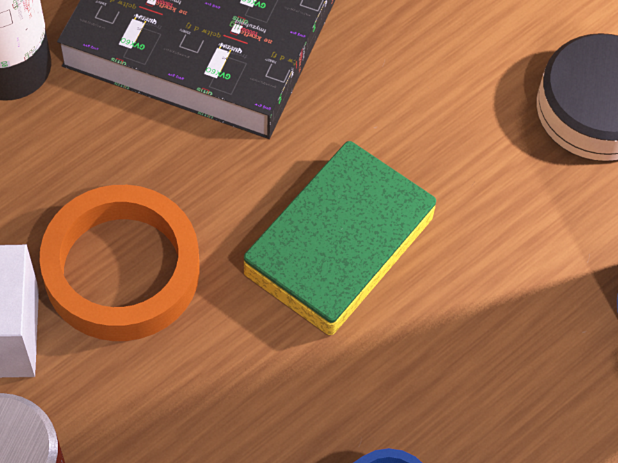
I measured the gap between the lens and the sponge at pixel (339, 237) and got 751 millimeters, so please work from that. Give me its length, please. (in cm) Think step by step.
Depth = 75.1 cm (from the question)
Edge pixels: (282, 302), (395, 170)
Apparent span = √((395 − 282)² + (302 − 170)²) = 174 px
Focal length ≈ 1540 px
Physical span = depth × apparent span ÷ focal length = 75.1 × 174 ÷ 1540 = 8.5 cm
